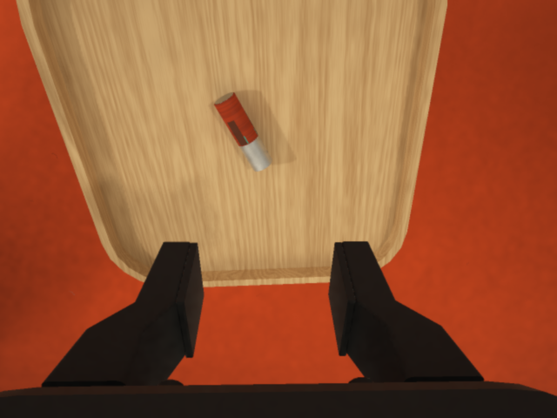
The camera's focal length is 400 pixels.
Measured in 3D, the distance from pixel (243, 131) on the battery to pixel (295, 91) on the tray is 1.6 inches.
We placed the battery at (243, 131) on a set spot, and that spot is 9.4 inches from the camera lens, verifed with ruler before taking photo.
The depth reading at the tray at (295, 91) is 9.4 inches.
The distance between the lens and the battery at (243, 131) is 9.4 inches.
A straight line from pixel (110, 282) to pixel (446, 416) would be 12.5 inches long.
